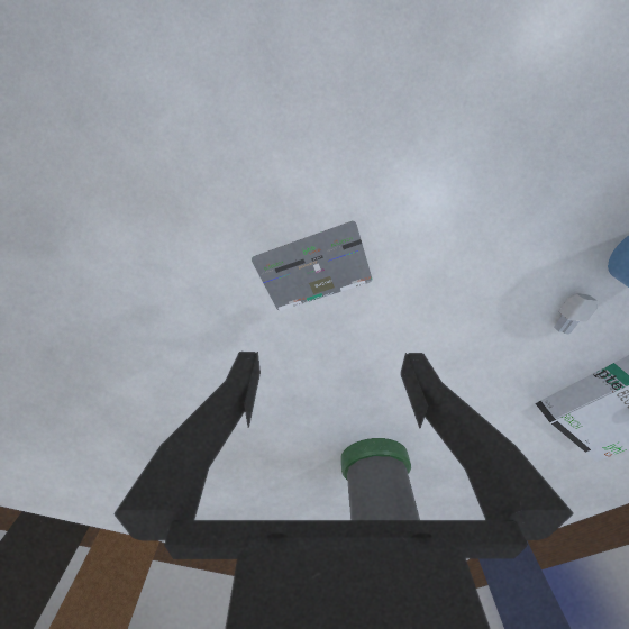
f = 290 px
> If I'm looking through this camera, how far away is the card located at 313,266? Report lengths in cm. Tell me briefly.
About 23.3 centimeters from the camera.
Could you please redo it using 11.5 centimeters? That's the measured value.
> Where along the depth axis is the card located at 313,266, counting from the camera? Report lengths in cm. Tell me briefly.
From what you told me, 11.5 centimeters.
